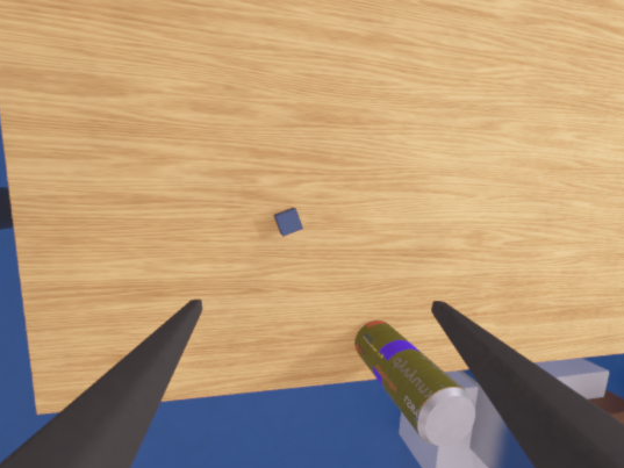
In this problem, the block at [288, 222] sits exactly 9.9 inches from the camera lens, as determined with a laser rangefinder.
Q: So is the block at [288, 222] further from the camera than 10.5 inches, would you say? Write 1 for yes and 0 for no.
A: 0
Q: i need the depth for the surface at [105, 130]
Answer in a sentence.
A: The camera is 8.8 inches from the surface at [105, 130].
